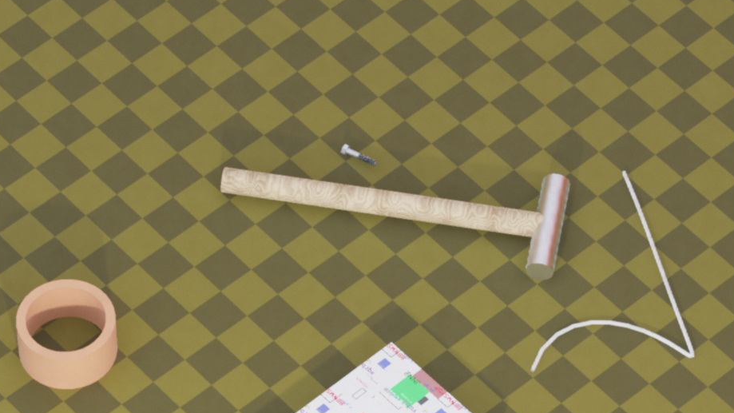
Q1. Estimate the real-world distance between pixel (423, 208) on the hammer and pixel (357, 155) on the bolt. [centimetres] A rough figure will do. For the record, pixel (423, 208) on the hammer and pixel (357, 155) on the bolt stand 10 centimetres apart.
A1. 10 centimetres

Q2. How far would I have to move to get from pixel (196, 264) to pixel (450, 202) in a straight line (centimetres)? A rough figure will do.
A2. 25 centimetres

